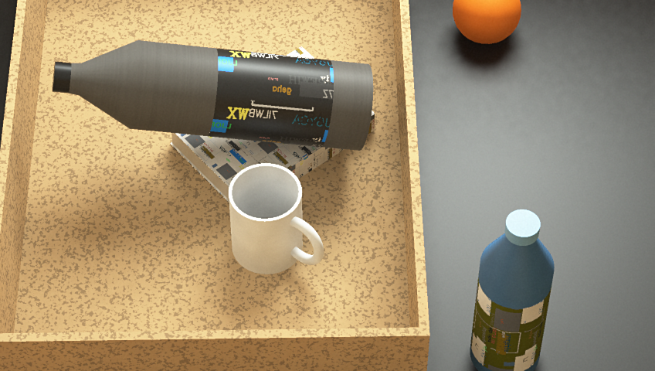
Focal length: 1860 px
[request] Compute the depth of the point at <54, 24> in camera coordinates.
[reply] 2.04 meters.
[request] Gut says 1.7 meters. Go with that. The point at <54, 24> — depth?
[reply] 2.04 meters.
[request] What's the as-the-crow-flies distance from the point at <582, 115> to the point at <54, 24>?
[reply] 0.58 meters.
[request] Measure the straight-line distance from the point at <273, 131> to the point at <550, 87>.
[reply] 0.34 meters.
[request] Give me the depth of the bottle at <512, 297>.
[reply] 1.65 meters.
